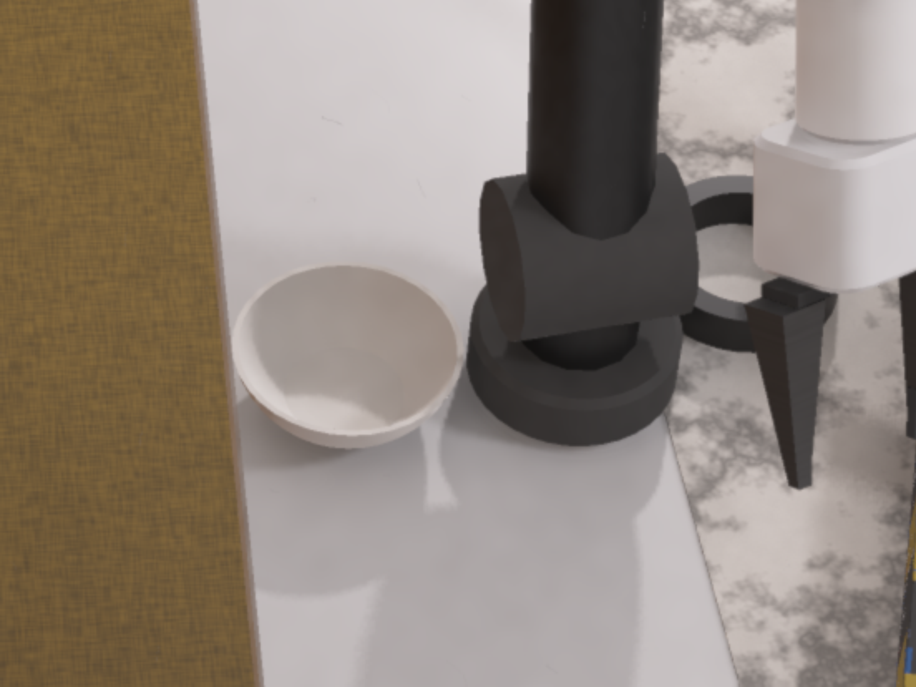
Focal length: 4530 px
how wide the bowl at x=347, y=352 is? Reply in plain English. Probably around 0.11 m.
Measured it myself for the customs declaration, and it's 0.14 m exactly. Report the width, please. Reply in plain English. 0.14 m wide.
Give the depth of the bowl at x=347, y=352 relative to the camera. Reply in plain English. Depth: 2.82 m.
